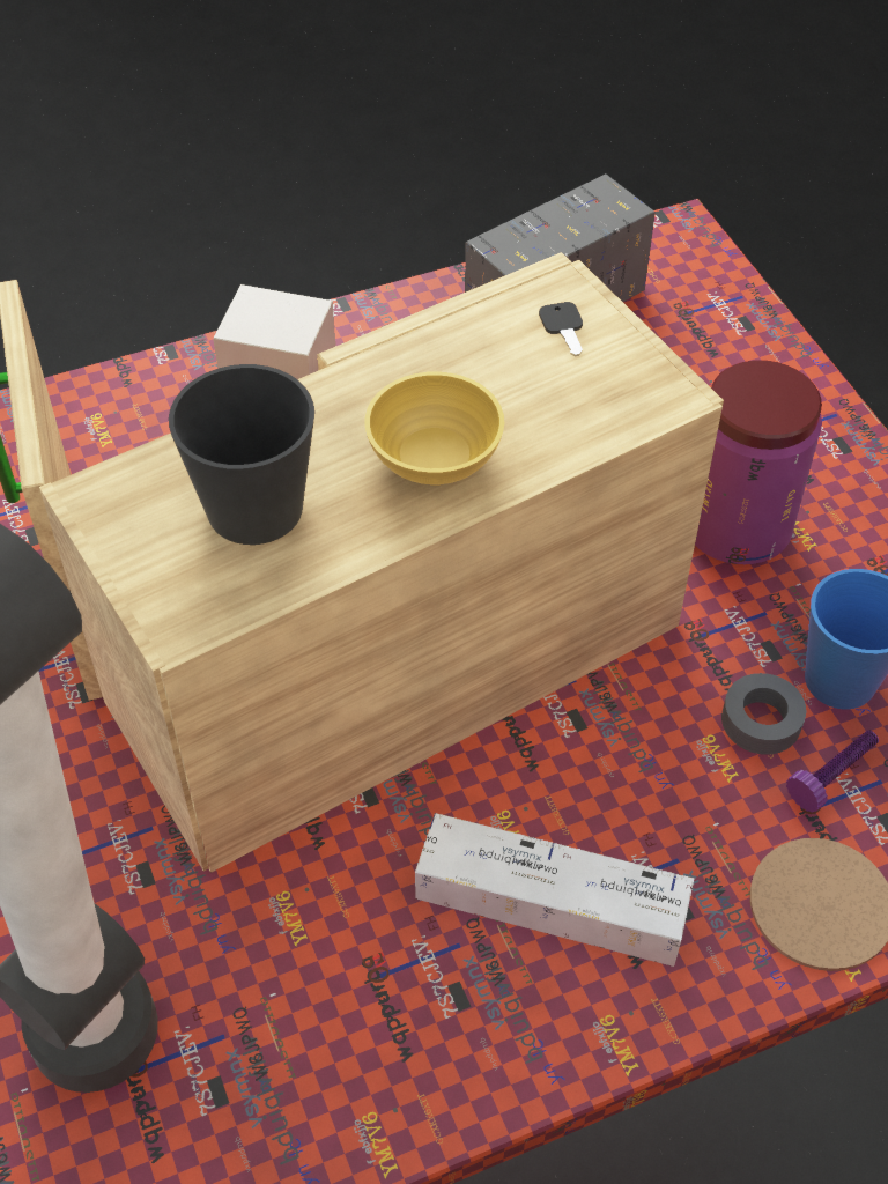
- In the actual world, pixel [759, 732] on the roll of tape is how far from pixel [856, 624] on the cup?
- ~116 mm.
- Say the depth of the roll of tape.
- ~1099 mm.
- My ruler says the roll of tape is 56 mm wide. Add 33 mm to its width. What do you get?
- 89 mm.
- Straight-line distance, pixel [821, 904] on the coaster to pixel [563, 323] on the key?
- ~427 mm.
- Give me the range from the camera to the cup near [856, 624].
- ~1148 mm.
